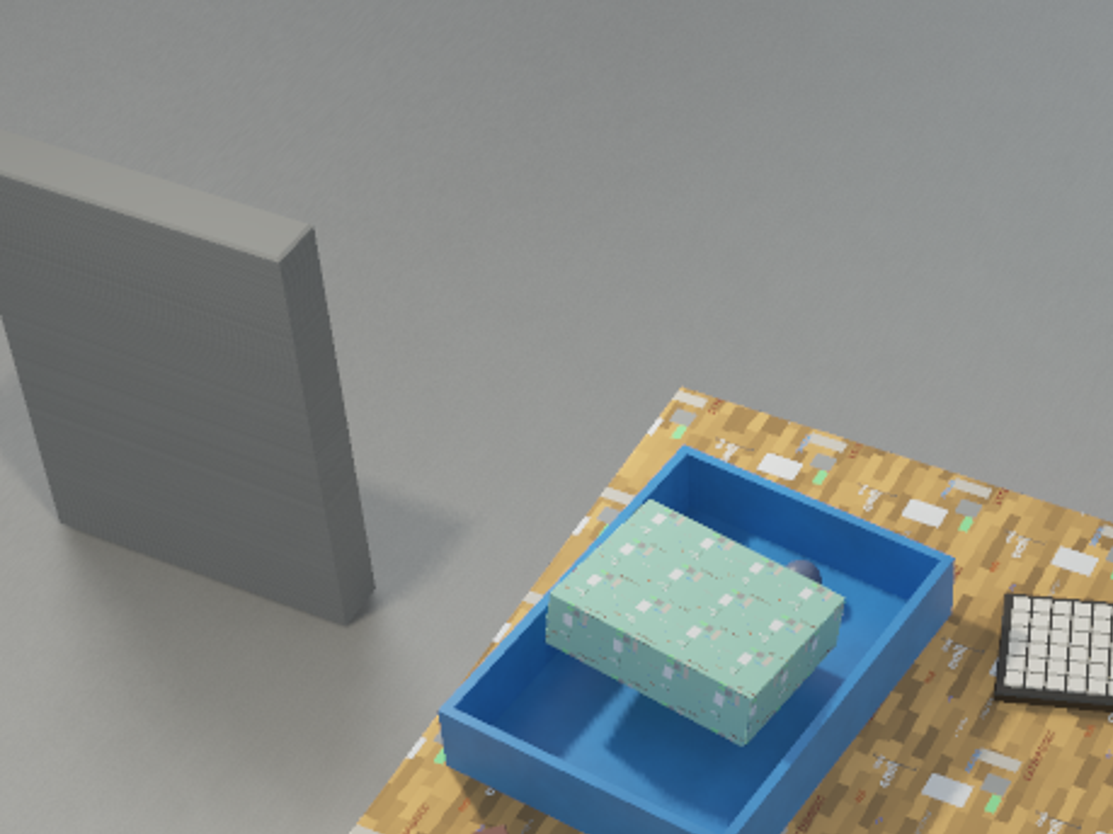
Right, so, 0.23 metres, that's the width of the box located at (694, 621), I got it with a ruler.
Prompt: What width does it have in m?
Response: 0.23

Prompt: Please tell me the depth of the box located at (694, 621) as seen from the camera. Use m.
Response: 2.44

